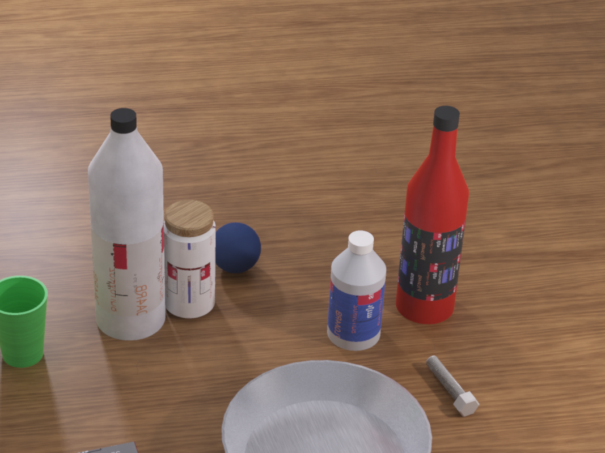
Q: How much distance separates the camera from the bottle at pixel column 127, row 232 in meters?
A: That's 1.91 meters.
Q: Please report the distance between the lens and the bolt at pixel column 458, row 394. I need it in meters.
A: The bolt at pixel column 458, row 394 sits about 1.94 meters away.
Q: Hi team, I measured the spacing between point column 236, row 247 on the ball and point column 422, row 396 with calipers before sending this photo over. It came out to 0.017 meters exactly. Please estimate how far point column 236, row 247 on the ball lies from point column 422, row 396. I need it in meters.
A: It looks closer to 0.32 meters, so I'd double-check that 0.017 meters.
